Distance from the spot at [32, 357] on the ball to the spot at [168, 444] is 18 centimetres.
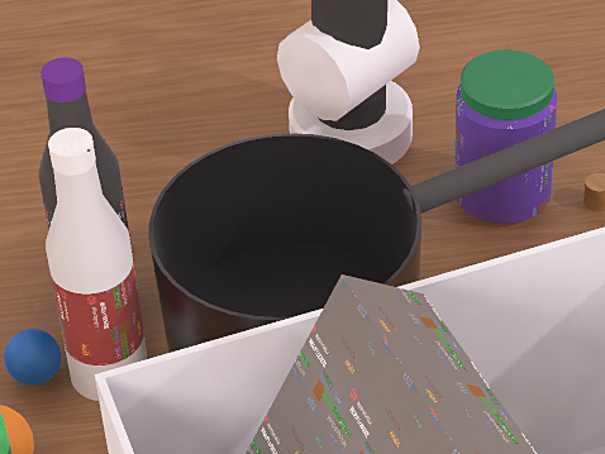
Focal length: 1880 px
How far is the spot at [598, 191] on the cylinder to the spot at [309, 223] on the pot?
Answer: It comes to 17.6 centimetres.
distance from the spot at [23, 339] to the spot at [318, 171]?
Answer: It comes to 19.6 centimetres.
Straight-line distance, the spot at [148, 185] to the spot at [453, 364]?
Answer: Straight line: 42.2 centimetres.
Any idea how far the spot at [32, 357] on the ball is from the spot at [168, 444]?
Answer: 18 centimetres
